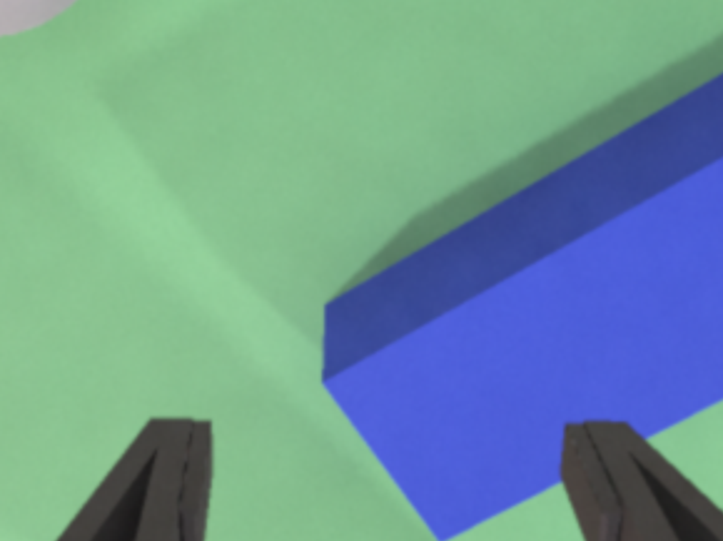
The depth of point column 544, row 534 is 24 centimetres.
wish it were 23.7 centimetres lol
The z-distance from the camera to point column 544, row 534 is 24 centimetres.
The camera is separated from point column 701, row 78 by 20.1 centimetres.
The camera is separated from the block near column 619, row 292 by 18.4 centimetres.
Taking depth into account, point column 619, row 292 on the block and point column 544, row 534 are 7.6 centimetres apart.
